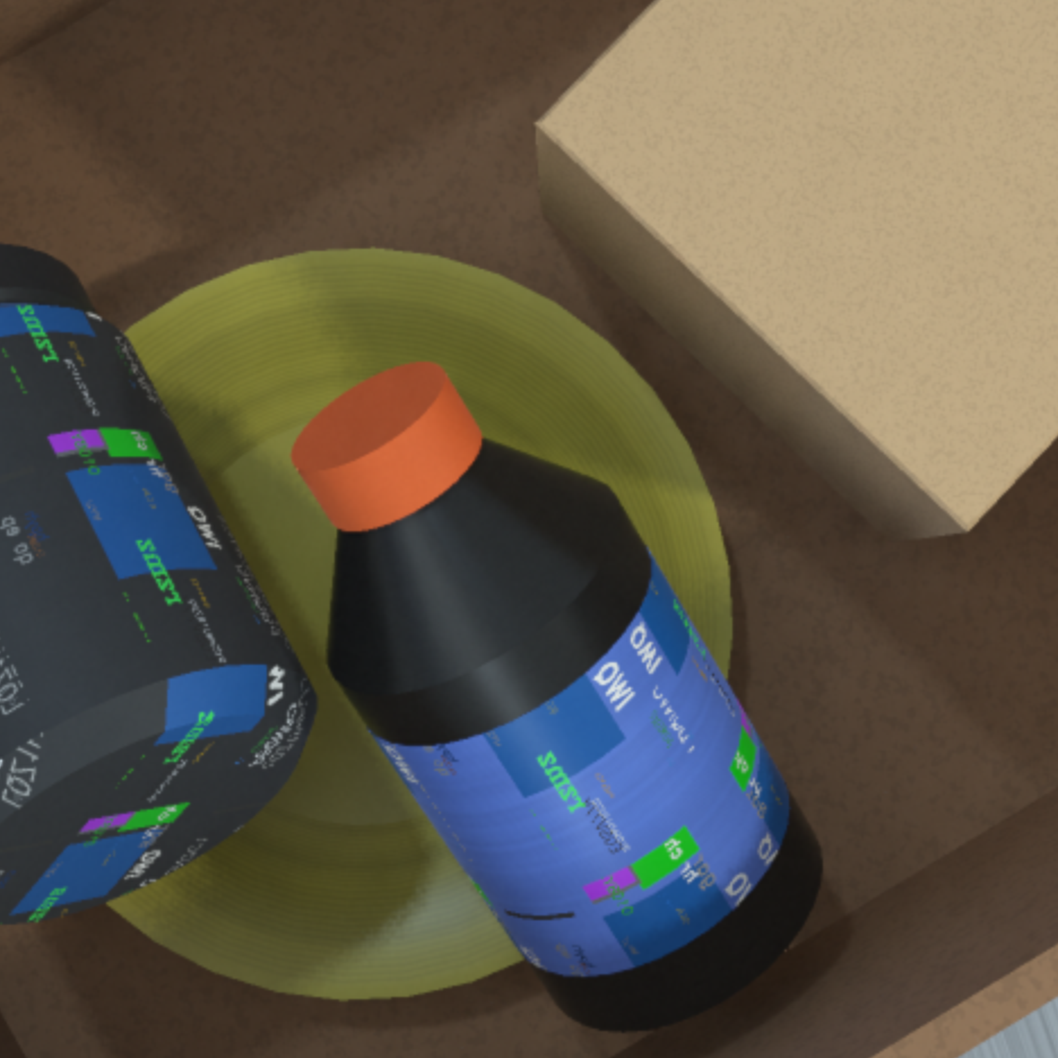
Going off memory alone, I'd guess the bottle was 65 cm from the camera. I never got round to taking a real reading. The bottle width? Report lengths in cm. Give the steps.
Depth ≈ 40.3 cm
Endpoints: (406, 782), (677, 601)
Size in pixels = √((677 − 406)² + (782 − 601)²) = 326 px
Focal length ≈ 2320 px
Physical size = depth × size in pixels ÷ focal length = 40.3 × 326 ÷ 2320 = 5.7 cm
